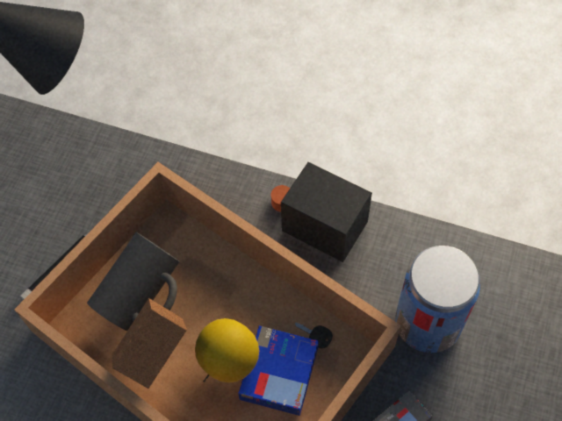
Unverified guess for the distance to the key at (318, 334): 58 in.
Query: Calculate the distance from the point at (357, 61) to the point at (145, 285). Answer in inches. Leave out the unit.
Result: 49.9
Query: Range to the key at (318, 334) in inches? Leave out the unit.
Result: 41.6
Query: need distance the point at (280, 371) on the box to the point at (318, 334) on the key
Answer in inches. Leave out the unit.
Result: 3
